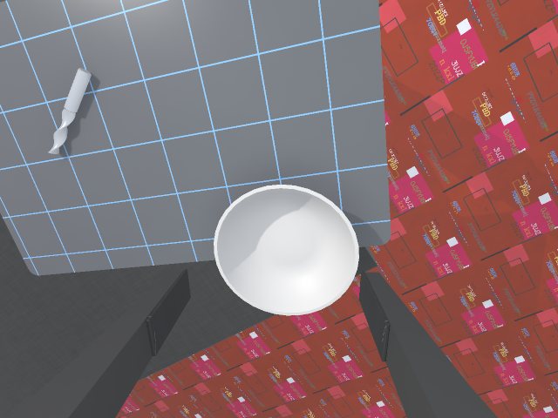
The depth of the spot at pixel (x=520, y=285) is 1.02 m.
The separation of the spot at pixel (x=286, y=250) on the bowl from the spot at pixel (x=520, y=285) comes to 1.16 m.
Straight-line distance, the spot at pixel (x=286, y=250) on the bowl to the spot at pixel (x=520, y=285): 1.16 m.
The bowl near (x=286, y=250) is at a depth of 0.26 m.
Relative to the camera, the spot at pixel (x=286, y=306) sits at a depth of 0.25 m.
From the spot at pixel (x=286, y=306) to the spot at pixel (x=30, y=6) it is 0.33 m.
